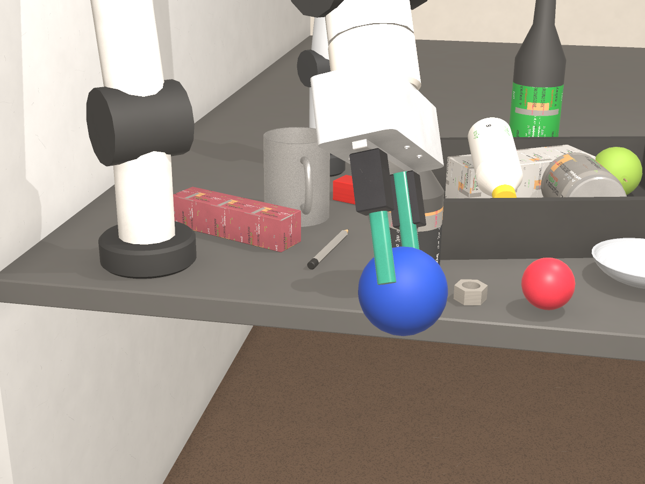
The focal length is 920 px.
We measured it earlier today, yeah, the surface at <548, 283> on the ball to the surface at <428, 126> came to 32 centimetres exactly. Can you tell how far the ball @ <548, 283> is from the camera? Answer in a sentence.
The scene depth at the ball @ <548, 283> is 97.2 centimetres.

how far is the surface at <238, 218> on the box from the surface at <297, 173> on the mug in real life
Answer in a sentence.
The 3D distance between the surface at <297, 173> on the mug and the surface at <238, 218> on the box comes to 10.4 centimetres.

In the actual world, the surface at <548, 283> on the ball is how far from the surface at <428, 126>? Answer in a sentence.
The vector from the surface at <548, 283> on the ball to the surface at <428, 126> has a length of 32 centimetres.

